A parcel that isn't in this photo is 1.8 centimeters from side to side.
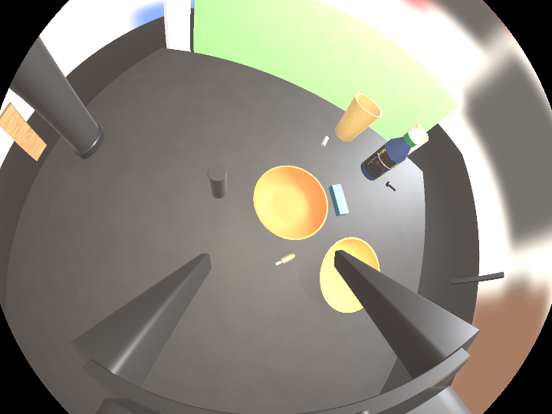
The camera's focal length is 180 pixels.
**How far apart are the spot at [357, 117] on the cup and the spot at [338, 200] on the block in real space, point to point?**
18.6 centimeters

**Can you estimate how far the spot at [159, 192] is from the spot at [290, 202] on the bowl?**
23.1 centimeters

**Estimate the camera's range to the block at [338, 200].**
33.3 centimeters

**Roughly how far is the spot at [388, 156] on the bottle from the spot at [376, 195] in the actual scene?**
10.4 centimeters

